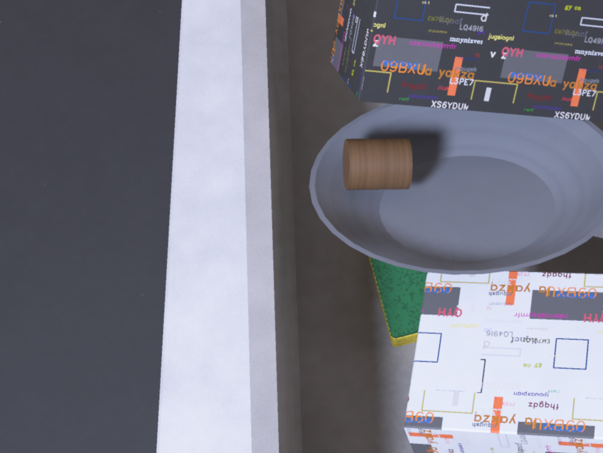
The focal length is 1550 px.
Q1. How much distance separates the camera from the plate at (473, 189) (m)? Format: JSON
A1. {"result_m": 0.854}

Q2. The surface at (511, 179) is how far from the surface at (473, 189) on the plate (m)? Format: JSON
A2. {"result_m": 0.022}

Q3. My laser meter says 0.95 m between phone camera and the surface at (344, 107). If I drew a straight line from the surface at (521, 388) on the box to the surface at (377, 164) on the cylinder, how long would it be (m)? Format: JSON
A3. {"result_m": 0.148}

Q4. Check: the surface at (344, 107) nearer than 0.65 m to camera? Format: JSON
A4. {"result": false}

